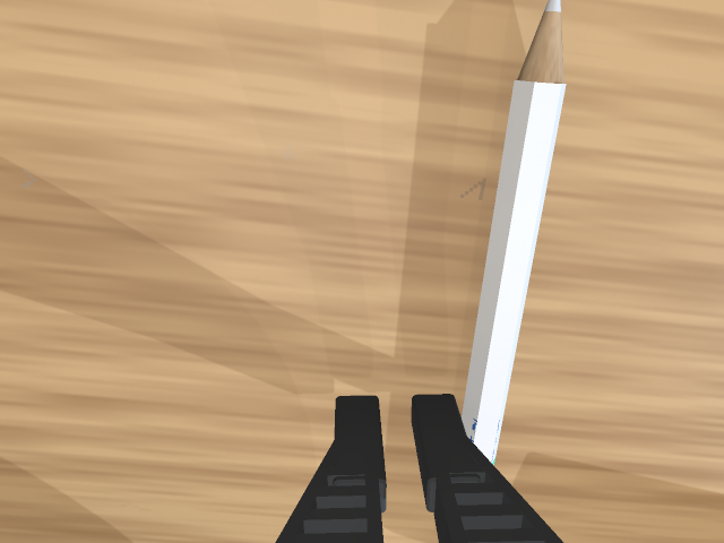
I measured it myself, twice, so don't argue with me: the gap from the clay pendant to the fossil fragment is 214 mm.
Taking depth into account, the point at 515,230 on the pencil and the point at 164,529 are 118 mm apart.
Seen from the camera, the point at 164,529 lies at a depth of 146 mm.
